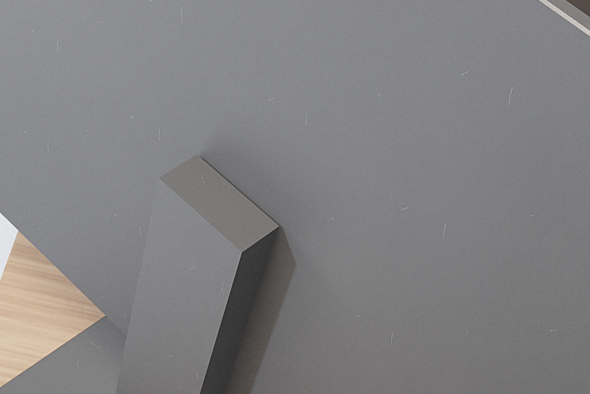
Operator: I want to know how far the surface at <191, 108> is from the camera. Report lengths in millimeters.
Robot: Roughly 567 mm.
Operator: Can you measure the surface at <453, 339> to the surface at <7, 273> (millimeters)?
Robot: Roughly 428 mm.
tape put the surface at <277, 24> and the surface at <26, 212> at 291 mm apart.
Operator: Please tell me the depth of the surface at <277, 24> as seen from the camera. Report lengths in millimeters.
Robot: Roughly 499 mm.
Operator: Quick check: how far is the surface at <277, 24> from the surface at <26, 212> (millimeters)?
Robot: 291 mm.
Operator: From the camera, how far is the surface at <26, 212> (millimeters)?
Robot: Roughly 732 mm.
